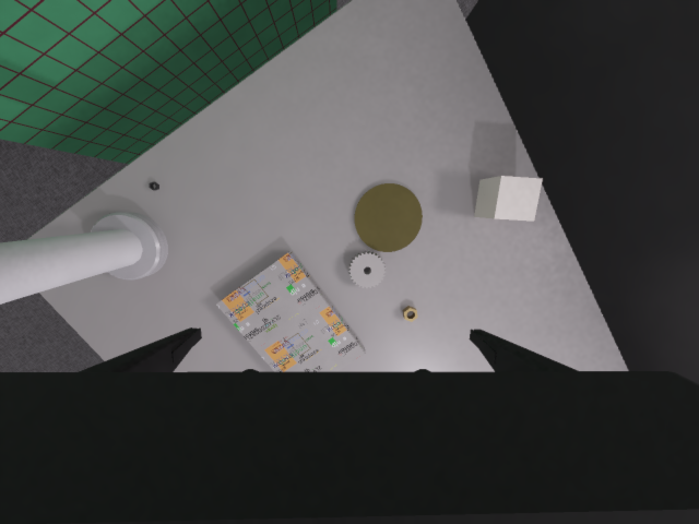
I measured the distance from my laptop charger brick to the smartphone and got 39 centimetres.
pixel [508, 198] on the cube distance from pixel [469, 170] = 7 centimetres
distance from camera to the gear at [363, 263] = 37 centimetres
